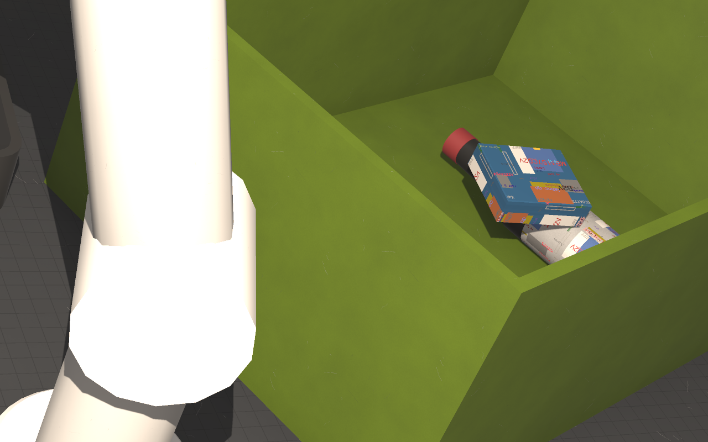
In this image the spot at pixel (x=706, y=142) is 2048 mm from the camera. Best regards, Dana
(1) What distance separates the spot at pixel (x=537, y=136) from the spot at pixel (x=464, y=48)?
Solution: Approx. 156 mm
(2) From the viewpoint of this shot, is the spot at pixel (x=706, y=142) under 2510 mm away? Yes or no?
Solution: Yes
